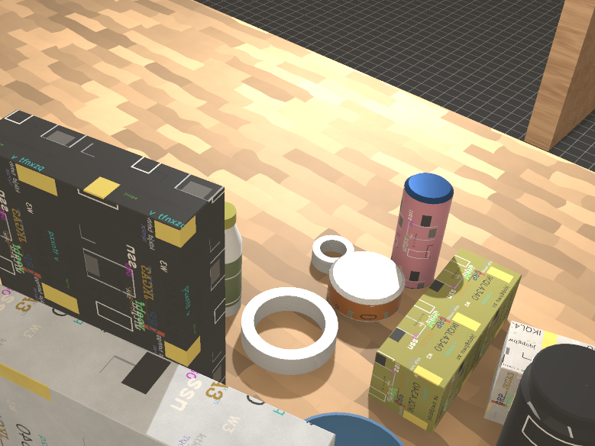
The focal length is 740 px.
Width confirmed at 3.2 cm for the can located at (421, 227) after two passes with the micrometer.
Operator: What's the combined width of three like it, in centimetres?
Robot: 9.6
